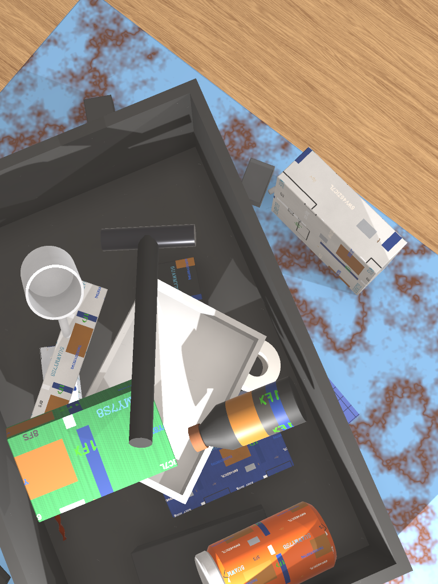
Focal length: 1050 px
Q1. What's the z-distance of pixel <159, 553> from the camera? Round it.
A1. 1.24 metres

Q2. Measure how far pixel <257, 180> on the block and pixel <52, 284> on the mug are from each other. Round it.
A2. 0.32 metres

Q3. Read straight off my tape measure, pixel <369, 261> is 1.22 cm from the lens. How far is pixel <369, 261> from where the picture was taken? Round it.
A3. I think there's been a mix-up: it looks like 1.22 metres, not 1.22 cm.

